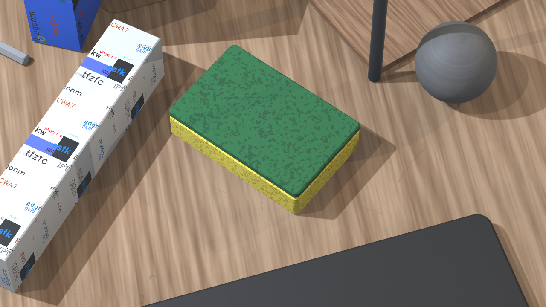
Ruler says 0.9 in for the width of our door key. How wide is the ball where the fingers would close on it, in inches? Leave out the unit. 2.2
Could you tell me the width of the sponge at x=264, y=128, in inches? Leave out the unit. 3
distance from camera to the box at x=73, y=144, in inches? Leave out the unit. 41.9
